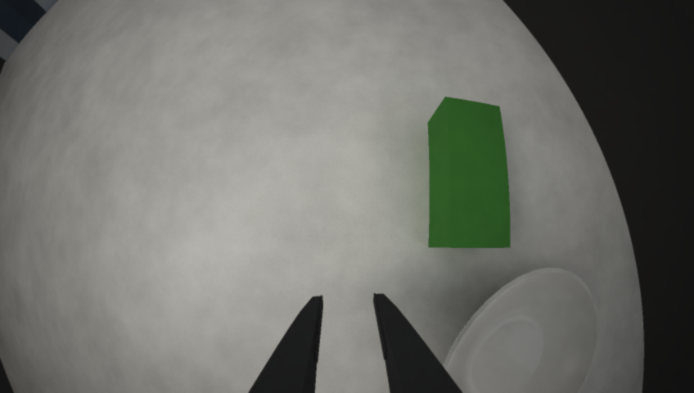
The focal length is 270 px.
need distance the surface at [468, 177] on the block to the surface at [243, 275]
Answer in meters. Measured point to point, the surface at [468, 177] on the block and the surface at [243, 275] are 0.15 m apart.
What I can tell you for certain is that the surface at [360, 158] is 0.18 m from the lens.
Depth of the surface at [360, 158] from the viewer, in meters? The camera is separated from the surface at [360, 158] by 0.18 m.
